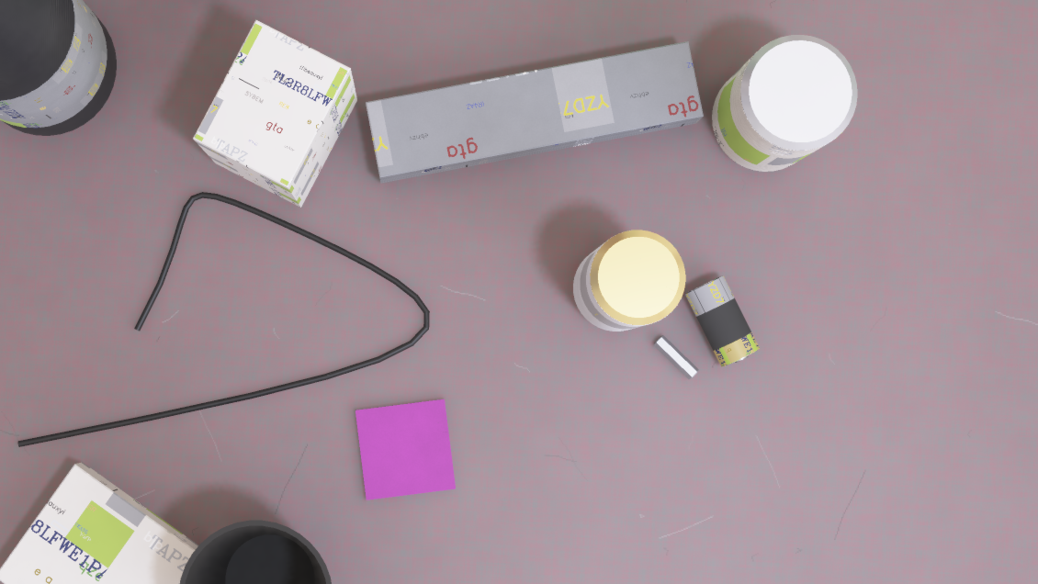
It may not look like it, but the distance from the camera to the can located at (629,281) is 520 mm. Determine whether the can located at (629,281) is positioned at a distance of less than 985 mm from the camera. yes
